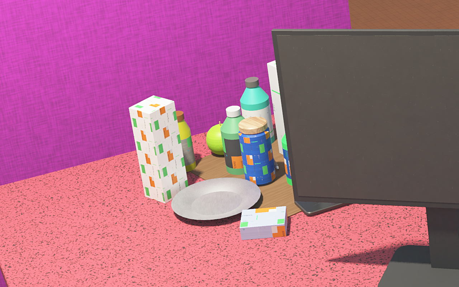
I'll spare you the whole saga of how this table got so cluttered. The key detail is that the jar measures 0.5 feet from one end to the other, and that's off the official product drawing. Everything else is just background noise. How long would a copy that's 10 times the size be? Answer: 5 feet
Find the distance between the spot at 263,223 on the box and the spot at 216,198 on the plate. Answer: approx. 0.7 feet
